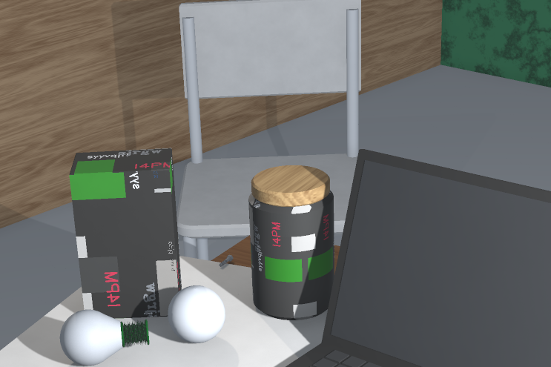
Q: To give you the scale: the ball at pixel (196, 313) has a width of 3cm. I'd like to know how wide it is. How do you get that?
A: True span ≈ 3.0 cm, as given
No estimate is needed, so the answer is 3.0 cm.
